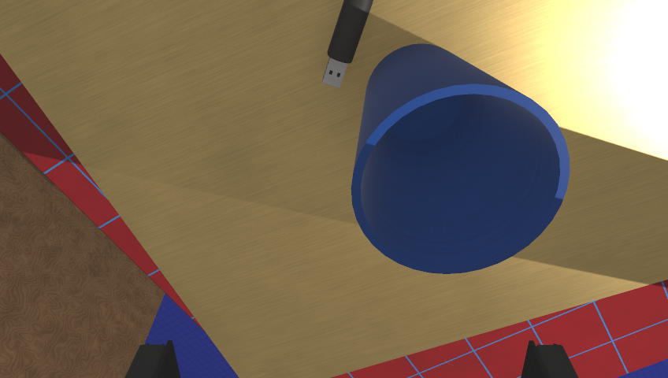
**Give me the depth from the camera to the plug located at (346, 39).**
21.2 cm

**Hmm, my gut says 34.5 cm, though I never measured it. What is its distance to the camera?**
21.2 cm

